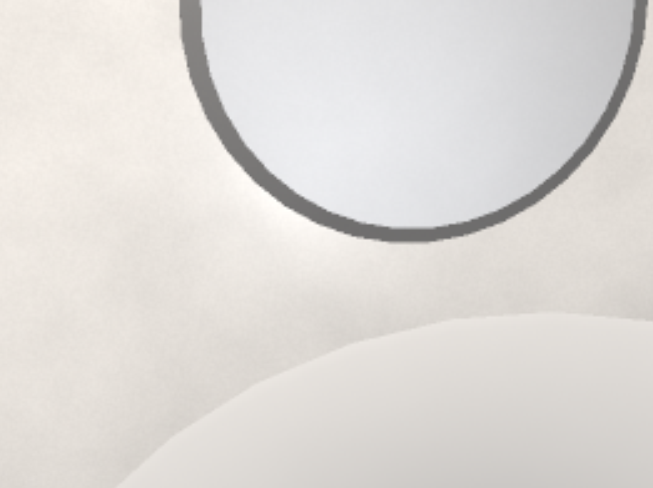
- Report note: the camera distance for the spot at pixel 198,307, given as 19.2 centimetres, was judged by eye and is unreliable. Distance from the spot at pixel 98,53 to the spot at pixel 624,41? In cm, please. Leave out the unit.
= 10.5
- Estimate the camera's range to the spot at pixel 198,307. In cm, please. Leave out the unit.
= 22.7
